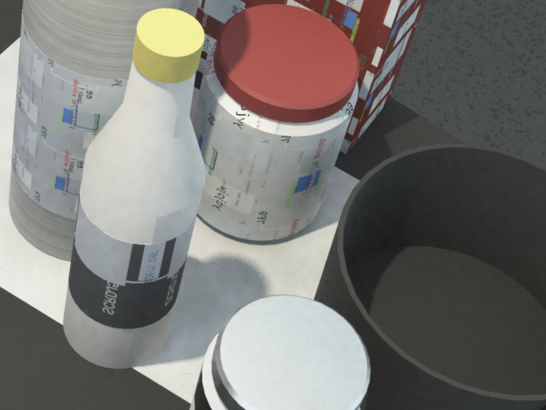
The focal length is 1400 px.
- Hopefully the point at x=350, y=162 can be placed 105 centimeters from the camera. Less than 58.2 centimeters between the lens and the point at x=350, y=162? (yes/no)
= No.
